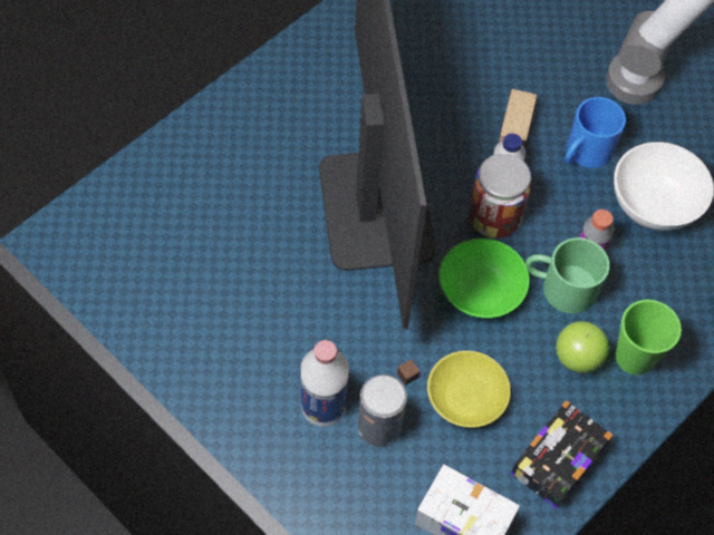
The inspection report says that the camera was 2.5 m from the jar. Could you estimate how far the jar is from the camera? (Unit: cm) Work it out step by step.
Depth = 250.0 cm (from the question)
So the depth is 250.0 cm.
